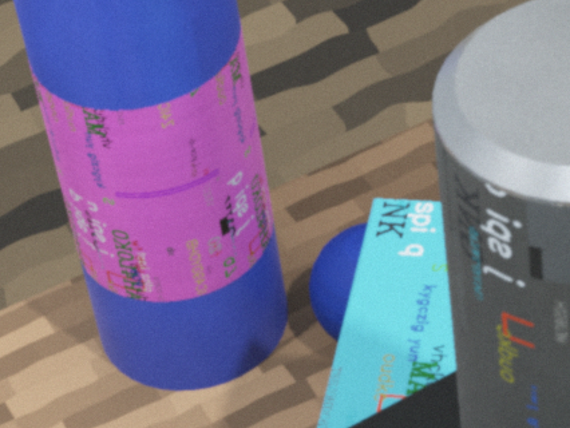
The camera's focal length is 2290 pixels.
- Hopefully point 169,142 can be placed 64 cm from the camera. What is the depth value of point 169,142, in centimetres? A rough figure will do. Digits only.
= 63
